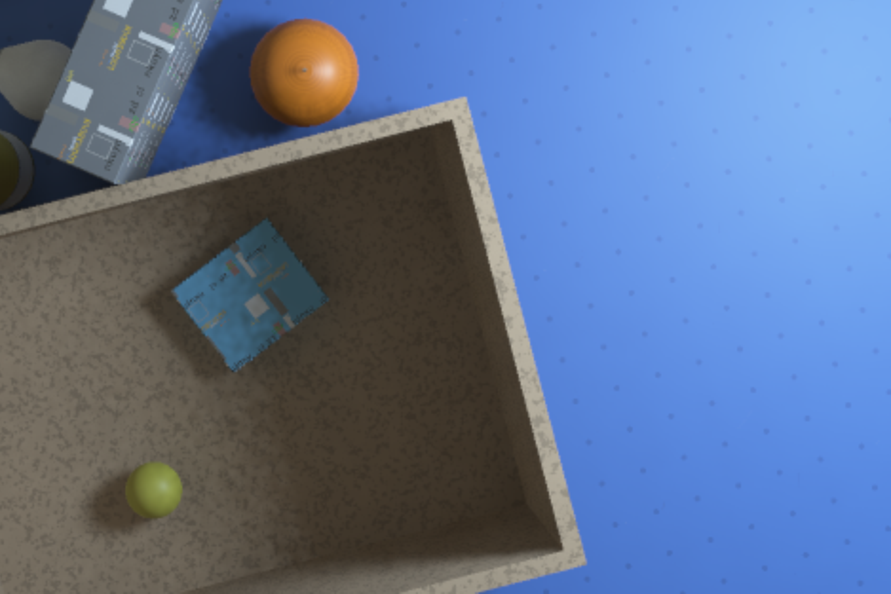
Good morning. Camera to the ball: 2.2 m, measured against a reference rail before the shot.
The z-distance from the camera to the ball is 2.2 m.
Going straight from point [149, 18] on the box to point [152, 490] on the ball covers 0.53 m.
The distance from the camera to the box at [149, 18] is 1.89 m.
